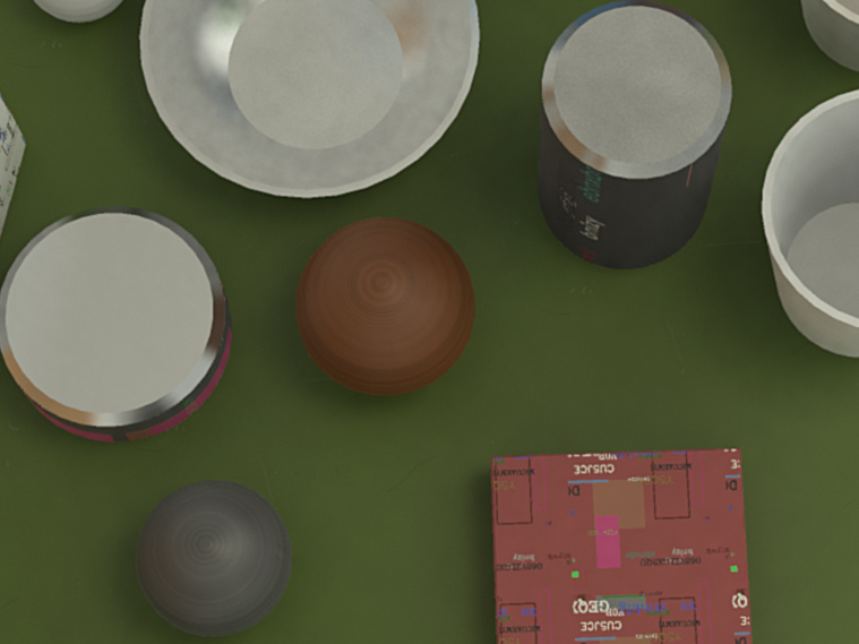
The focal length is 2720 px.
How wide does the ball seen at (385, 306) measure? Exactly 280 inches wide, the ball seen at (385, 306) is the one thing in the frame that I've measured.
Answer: 280 inches can't be right. It looks like about 2.6 inches.
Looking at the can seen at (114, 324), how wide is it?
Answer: 3.3 inches
